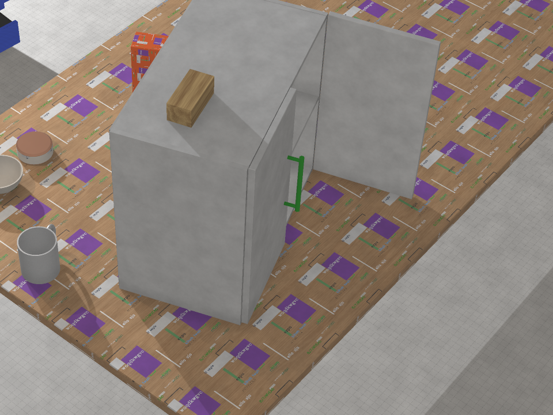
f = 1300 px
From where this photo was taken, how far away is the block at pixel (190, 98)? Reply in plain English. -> The camera sees the block at pixel (190, 98) at a depth of 8.2 feet.
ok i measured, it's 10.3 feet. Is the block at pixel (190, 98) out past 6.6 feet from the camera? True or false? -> True.
